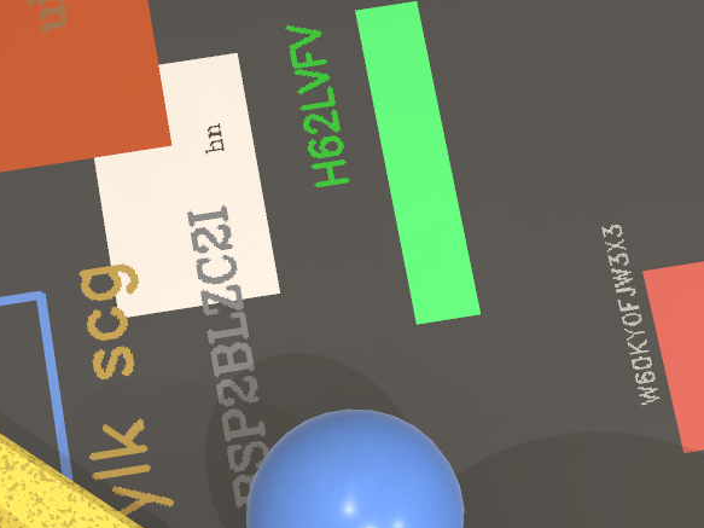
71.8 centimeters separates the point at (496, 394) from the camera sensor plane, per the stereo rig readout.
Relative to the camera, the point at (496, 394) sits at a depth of 71.8 centimeters.
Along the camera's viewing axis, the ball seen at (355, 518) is 66.2 centimeters out.
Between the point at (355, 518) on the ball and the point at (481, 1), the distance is 14.6 centimeters.
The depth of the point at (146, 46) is 75.5 centimeters.
